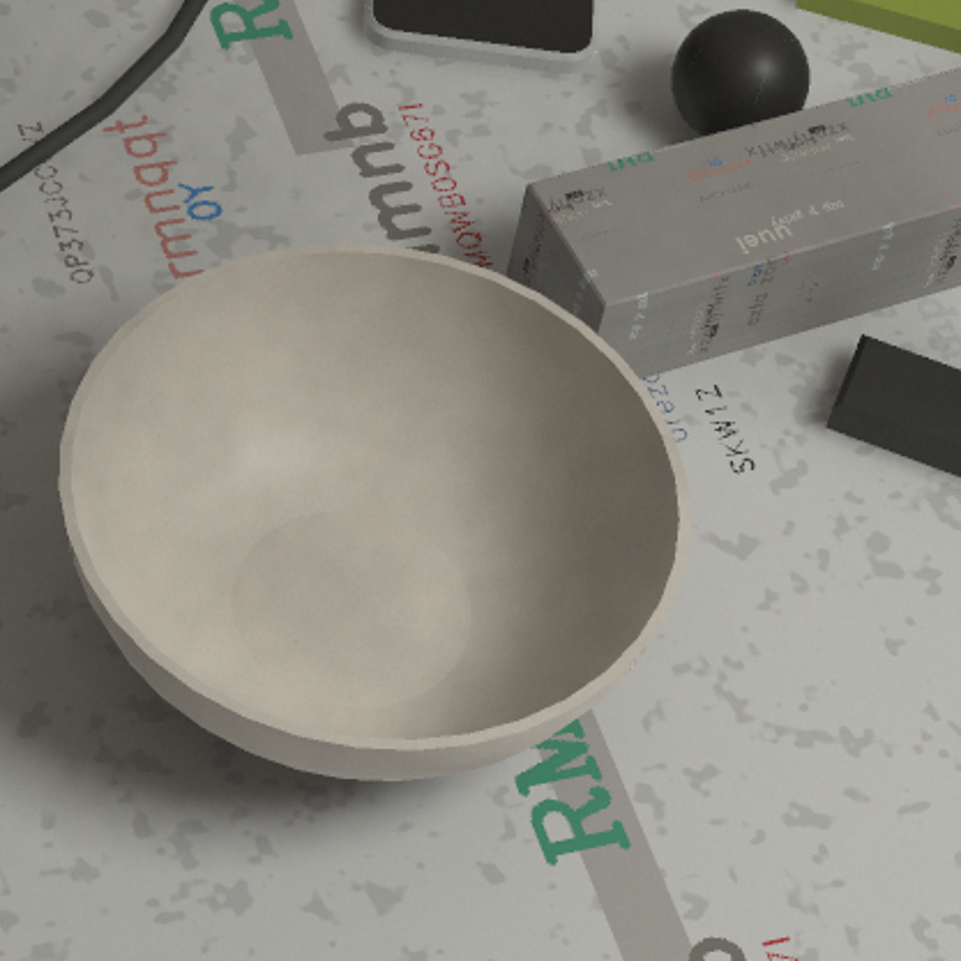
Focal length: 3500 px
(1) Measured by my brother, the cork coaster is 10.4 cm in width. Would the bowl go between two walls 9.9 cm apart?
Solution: no
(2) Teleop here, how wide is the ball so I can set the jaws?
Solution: ~3.8 cm
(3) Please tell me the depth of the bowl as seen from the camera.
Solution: ~92.2 cm
